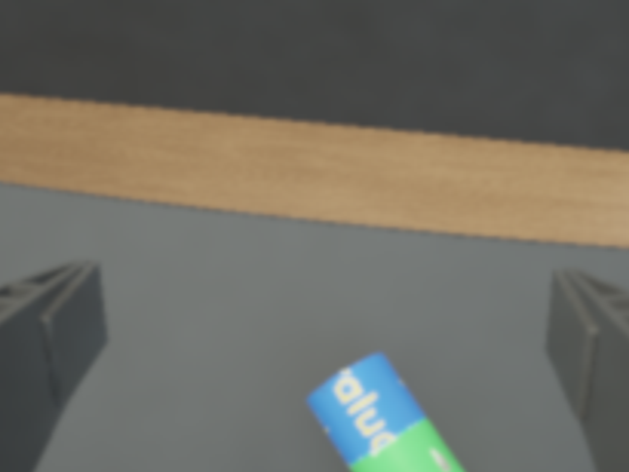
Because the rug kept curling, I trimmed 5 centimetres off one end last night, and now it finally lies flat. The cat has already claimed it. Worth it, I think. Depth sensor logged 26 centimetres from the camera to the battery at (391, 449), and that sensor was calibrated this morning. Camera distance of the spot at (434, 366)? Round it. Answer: Depth: 30 centimetres.
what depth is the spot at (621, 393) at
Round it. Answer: 12 centimetres.
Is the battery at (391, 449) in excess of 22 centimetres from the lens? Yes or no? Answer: yes
